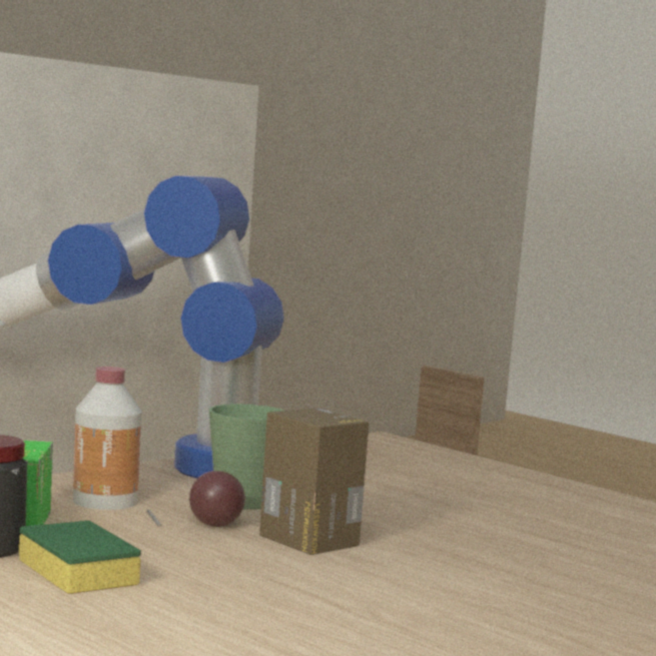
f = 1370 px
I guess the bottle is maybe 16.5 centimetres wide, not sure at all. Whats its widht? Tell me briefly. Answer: Edge to edge, the bottle spans 6.6 centimetres.
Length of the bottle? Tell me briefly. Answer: The true length of the bottle, not its pixel size, is 14.7 centimetres.
